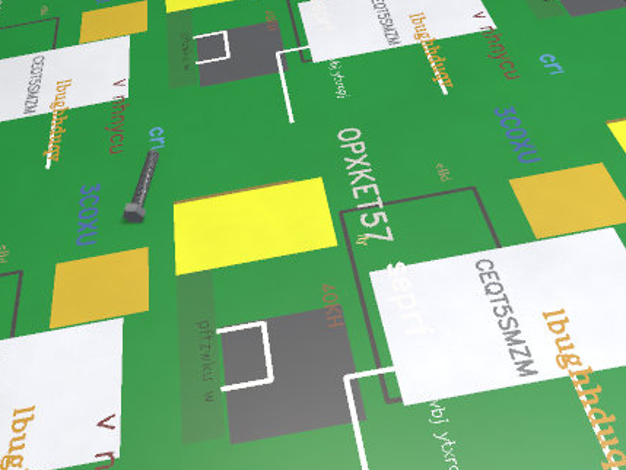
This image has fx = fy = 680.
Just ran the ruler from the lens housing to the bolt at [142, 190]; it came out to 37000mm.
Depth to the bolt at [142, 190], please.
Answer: It looks closer to 324mm, so I'd double-check that 37000mm.
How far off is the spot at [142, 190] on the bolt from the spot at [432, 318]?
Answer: My estimate is 150mm.
